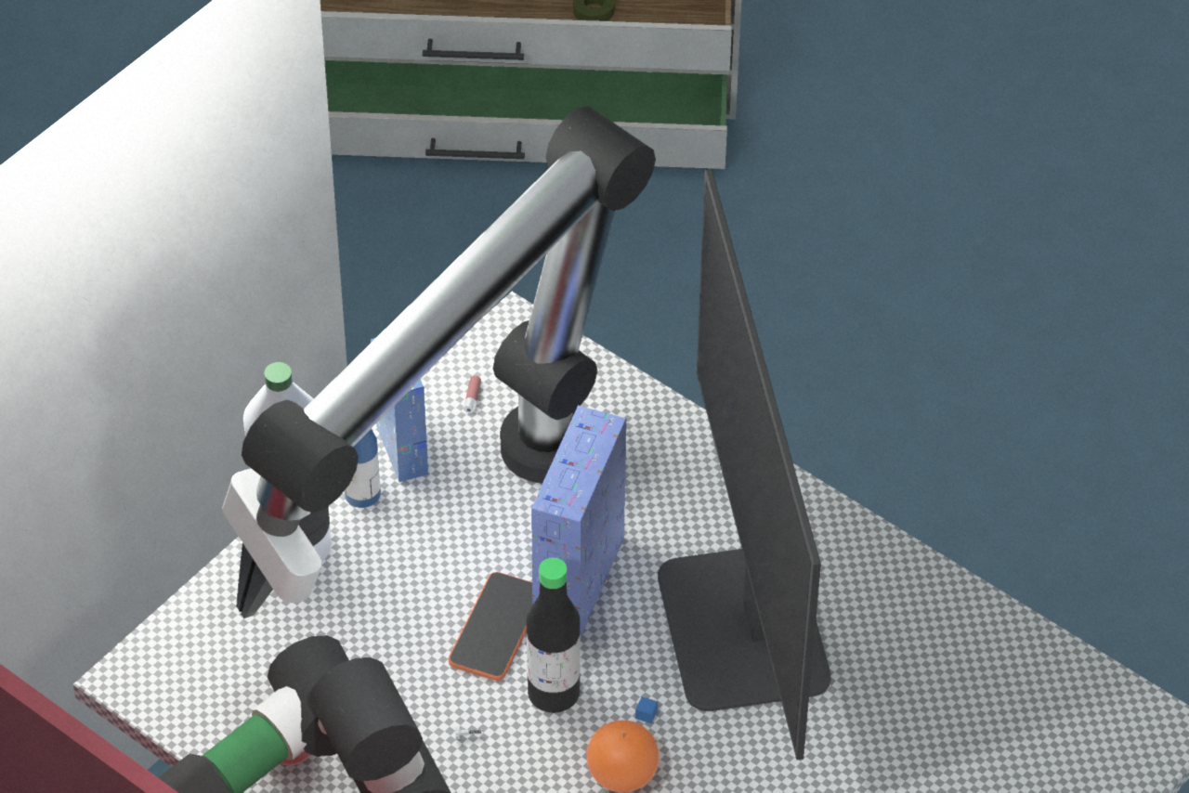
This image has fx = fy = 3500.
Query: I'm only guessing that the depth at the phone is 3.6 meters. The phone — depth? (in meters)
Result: about 4.07 meters
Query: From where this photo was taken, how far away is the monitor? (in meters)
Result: about 3.77 meters
